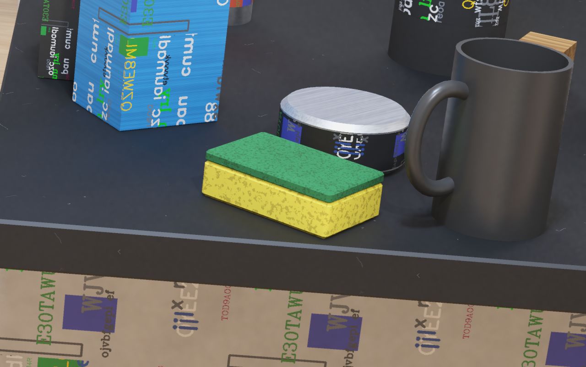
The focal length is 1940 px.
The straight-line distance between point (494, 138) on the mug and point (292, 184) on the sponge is 12.1 centimeters.
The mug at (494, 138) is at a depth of 113 centimeters.
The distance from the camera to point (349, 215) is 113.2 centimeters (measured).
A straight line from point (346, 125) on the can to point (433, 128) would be 14.4 centimeters long.
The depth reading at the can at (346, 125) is 121.2 centimeters.
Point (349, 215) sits 113.2 centimeters from the camera.
